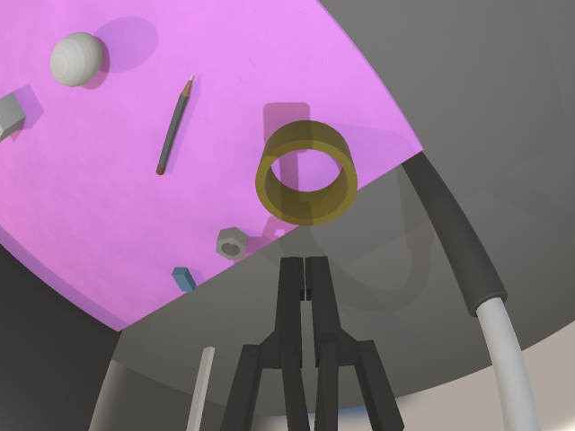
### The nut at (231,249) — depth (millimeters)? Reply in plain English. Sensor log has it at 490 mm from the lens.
Measured from the camera, the nut at (231,249) is 490 mm away.

